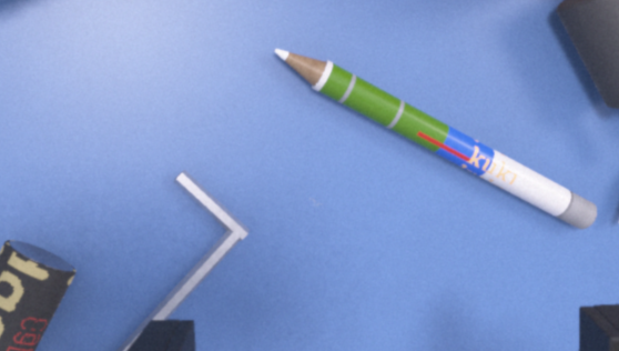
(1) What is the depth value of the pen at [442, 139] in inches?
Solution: 8.2 in.
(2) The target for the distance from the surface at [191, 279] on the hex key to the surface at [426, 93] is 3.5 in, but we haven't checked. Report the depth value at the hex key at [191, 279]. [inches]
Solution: 7.9 in.
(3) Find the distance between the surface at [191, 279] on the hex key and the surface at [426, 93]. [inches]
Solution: 3.3 in.
